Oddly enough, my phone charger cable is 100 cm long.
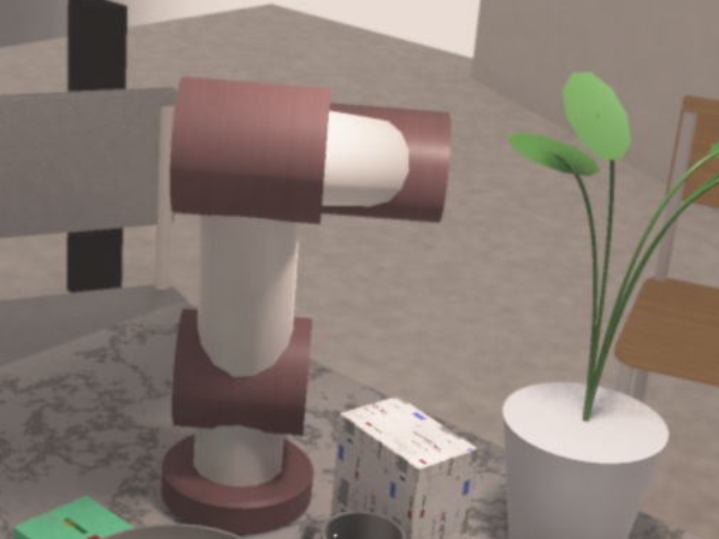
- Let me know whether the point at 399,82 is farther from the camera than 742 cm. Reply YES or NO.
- NO
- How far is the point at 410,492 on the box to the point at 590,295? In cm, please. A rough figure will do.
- Measured point to point, the point at 410,492 on the box and the point at 590,295 are 296 cm apart.
